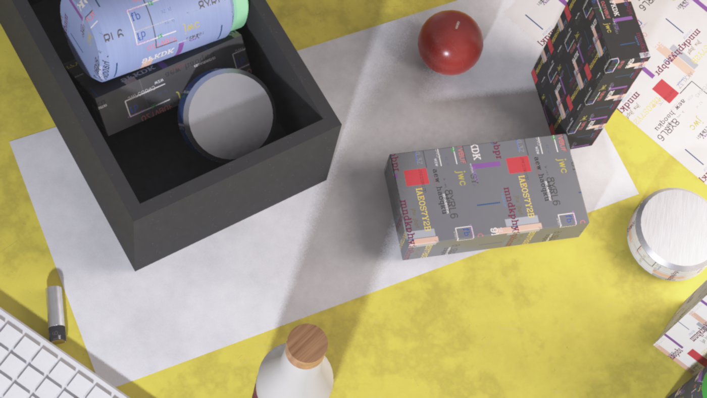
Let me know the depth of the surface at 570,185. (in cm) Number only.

133.9

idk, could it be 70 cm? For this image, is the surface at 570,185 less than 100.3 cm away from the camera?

nope

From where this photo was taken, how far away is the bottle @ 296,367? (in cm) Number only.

105.4

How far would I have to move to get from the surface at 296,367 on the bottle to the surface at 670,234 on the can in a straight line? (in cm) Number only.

45

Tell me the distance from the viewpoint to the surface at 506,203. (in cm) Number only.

132.3

